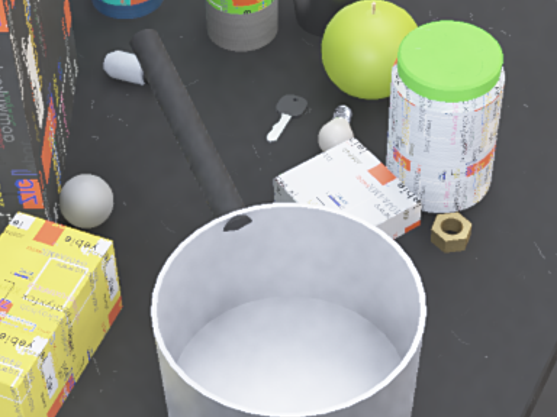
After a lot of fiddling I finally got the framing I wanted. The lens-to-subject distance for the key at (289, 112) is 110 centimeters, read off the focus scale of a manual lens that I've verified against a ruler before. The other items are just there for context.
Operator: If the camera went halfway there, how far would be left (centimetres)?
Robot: 55 centimeters
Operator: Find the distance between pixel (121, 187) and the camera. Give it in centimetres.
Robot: 105.3 centimeters
